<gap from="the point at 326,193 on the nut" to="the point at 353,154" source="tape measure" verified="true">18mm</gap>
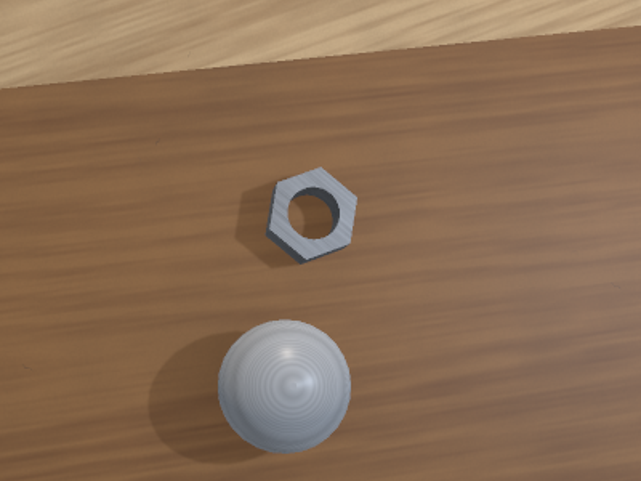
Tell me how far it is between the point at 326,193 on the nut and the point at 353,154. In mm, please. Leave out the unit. 18
